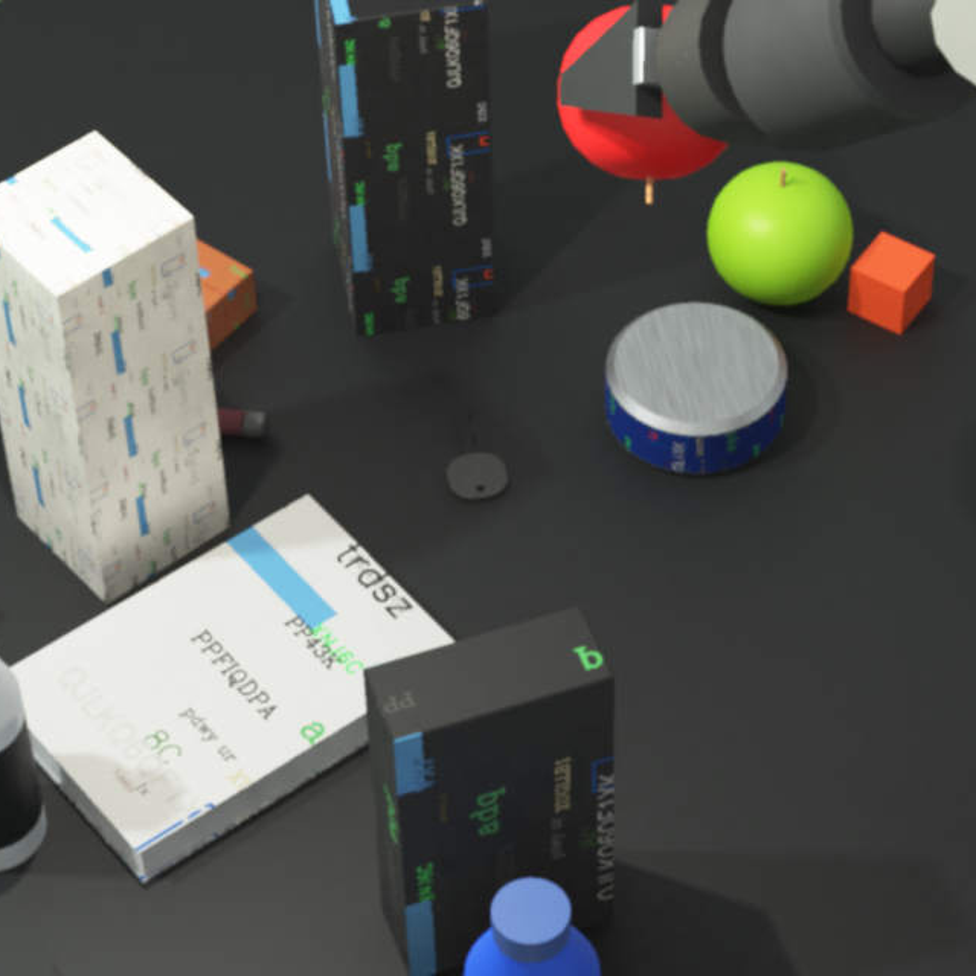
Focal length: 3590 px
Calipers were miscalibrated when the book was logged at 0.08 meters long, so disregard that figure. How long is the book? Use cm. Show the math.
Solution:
Depth ≈ 158.0 cm
Edges: (59, 786), (390, 579)
Size in pixels = √((390 − 59)² + (786 − 579)²) = 390 px
Real size = depth × size in pixels / focal length = 158.0 × 390 / 3590 = 17.2 cm
